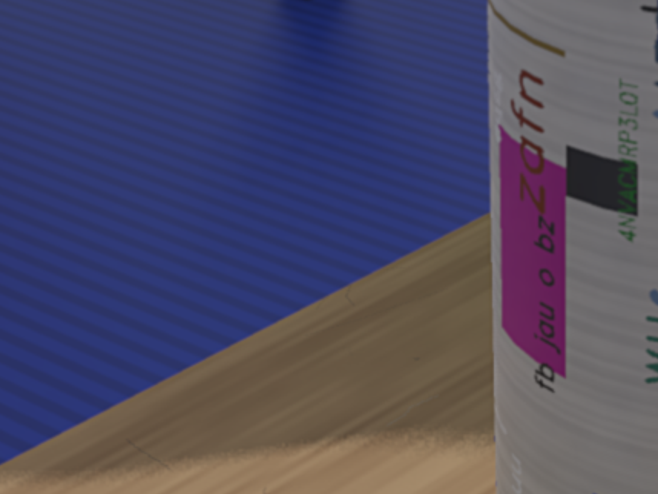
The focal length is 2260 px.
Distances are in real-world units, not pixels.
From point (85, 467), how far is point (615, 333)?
5.2 inches
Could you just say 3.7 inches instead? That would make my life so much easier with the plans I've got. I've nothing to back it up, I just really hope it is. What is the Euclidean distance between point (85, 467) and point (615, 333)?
5.2 inches
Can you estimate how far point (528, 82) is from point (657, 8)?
0.9 inches
